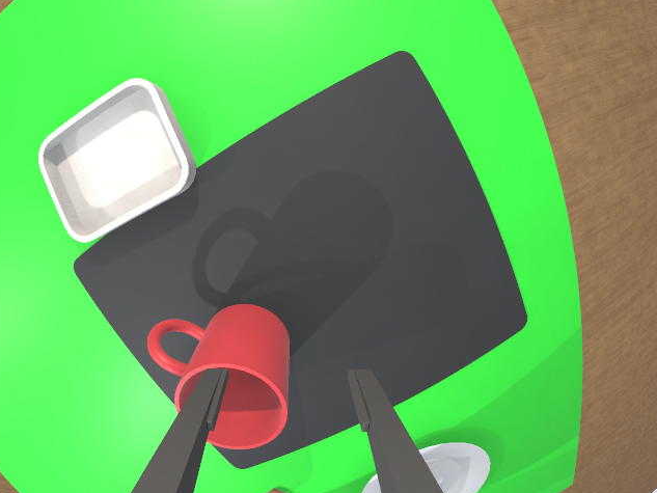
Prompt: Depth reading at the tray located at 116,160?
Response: 253 millimeters

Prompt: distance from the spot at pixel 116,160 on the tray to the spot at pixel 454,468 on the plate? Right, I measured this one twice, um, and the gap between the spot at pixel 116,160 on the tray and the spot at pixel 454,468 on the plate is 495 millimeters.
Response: 495 millimeters

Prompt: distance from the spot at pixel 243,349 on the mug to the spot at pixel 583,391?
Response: 2097 millimeters

